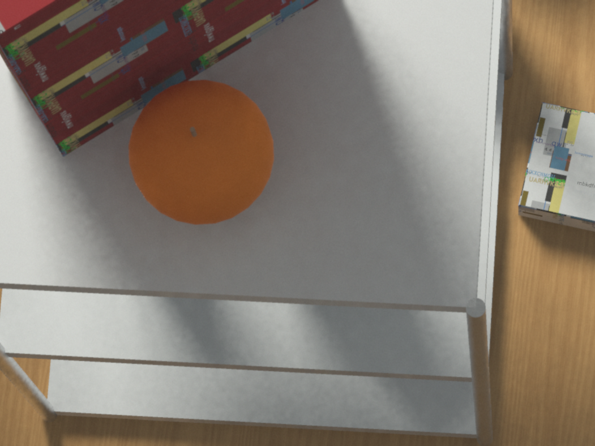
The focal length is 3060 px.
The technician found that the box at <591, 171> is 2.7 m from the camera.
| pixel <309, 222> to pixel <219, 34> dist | 0.15 m |
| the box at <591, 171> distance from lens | 2.7 m |
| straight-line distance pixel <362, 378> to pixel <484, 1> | 0.57 m |
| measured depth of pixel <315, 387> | 2.69 m |
